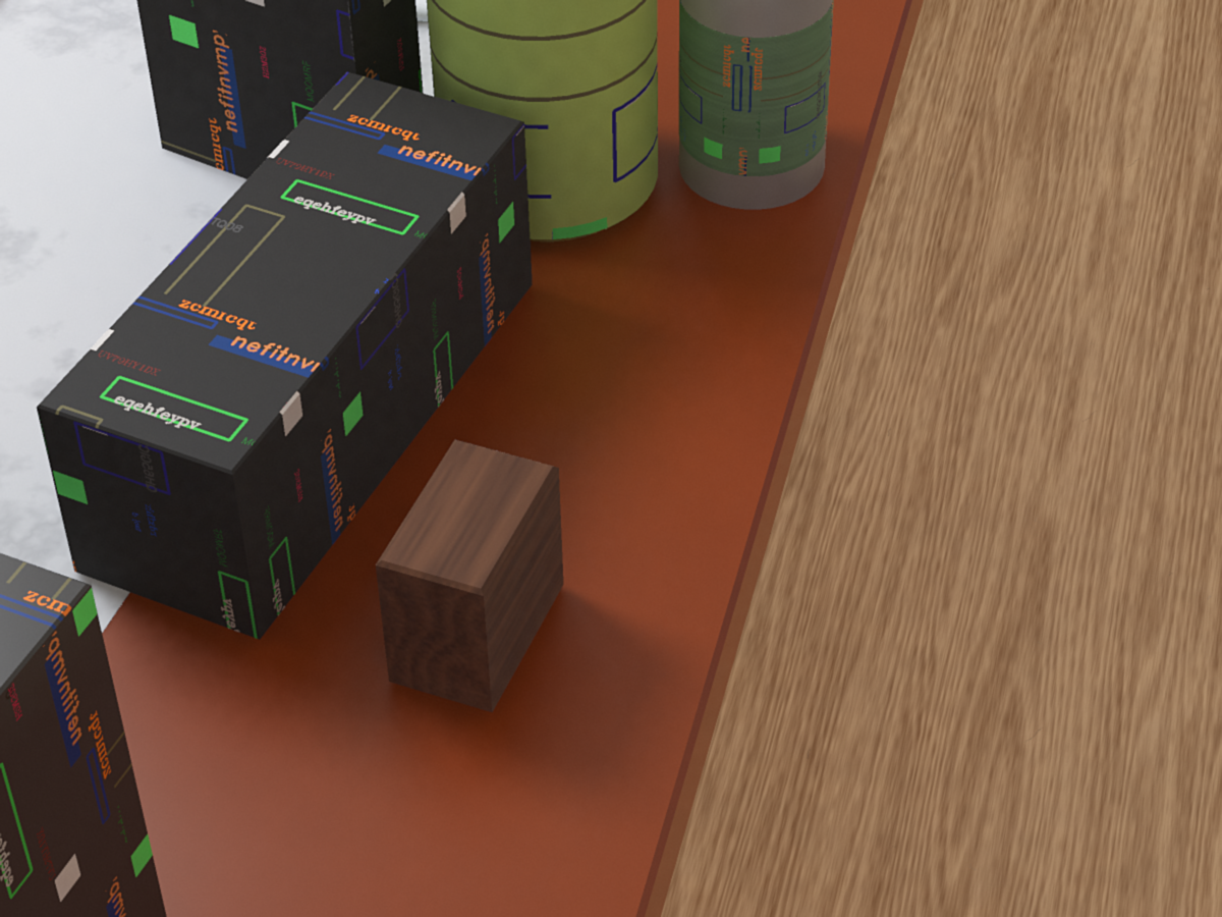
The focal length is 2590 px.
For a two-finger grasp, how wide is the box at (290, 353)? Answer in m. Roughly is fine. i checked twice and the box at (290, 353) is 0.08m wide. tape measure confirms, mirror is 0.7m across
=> 0.08
